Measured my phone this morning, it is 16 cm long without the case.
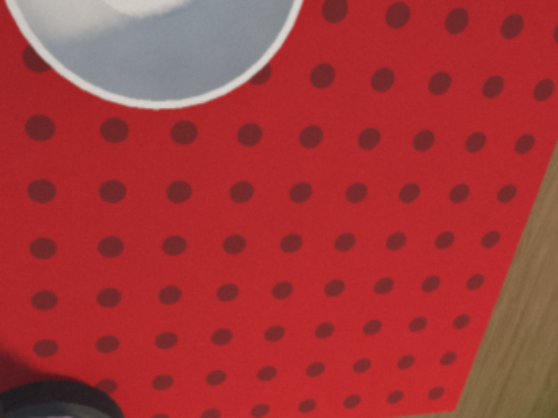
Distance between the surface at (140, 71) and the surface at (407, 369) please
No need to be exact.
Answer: 28 cm
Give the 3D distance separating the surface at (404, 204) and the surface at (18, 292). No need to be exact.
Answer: 21 cm
